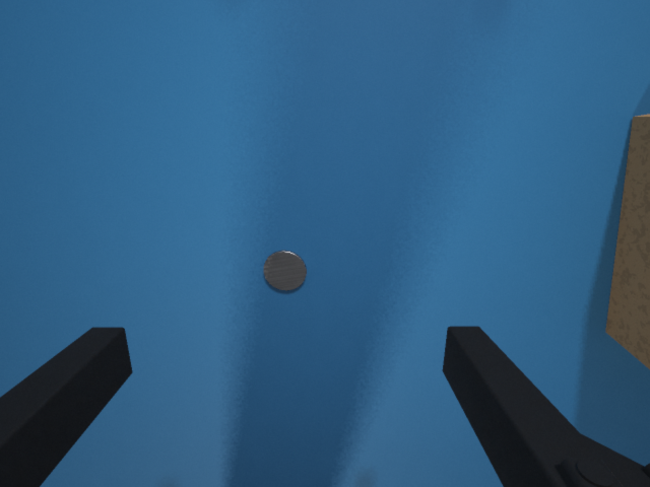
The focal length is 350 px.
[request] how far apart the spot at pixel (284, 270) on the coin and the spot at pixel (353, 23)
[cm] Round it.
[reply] The segment joining the spot at pixel (284, 270) on the coin and the spot at pixel (353, 23) has a length of 12 centimetres.
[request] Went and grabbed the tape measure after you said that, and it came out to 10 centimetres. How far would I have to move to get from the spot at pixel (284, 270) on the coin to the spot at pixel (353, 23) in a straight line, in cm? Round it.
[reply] From the spot at pixel (284, 270) on the coin to the spot at pixel (353, 23) it is 10 centimetres.
